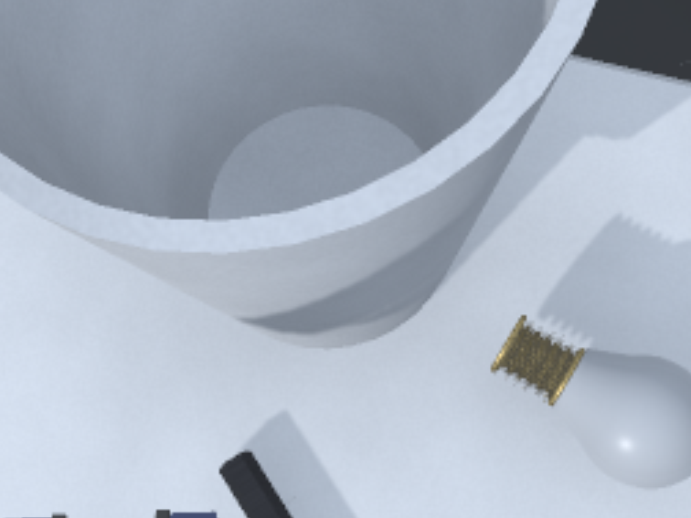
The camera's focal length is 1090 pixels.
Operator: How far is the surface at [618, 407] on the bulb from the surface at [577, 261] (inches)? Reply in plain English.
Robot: roughly 1.4 in
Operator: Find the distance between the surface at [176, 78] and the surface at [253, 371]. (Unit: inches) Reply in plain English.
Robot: Looks like 2.3 in.
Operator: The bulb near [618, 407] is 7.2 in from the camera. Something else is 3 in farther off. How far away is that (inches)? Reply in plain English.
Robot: It works out to 10.2 in.
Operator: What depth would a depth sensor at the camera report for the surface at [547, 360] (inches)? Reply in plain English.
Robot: It's 7.5 in away.
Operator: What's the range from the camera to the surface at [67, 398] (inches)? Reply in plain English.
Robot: 8.3 in from the camera.
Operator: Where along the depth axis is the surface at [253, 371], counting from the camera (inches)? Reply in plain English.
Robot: Depth: 8.2 in.
